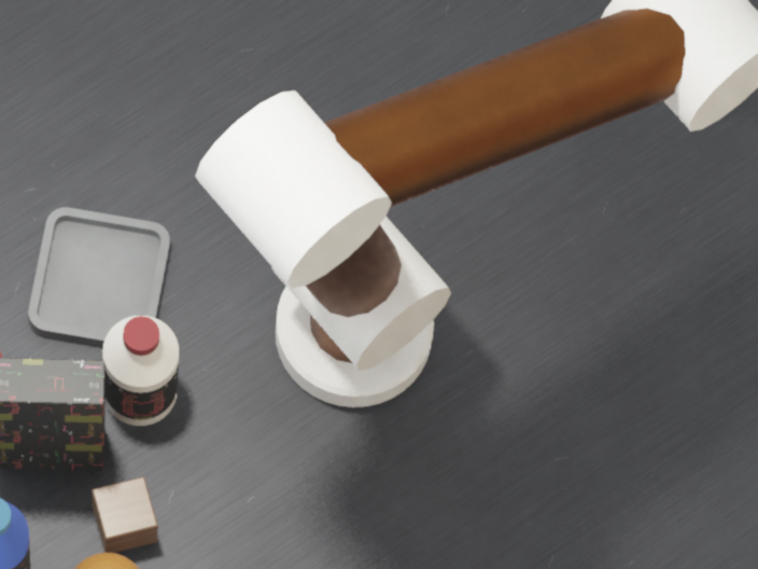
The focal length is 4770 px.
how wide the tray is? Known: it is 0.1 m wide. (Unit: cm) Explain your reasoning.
True span = 10.0 cm (as stated)
No estimate is needed, so the answer is 10.0 cm.
